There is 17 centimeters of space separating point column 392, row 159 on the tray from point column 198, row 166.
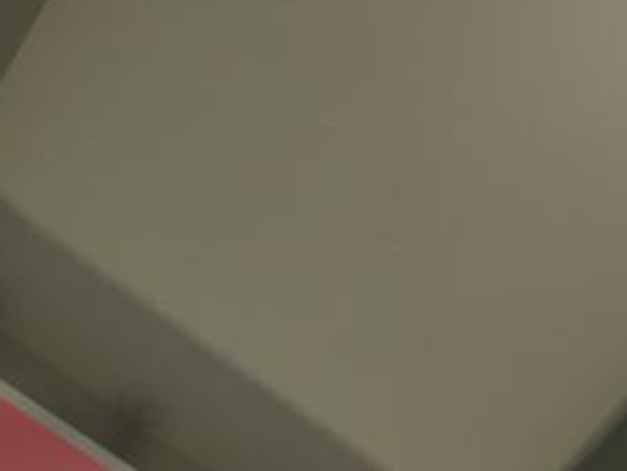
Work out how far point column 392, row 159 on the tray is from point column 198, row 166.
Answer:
It's 17 centimeters, as stated.
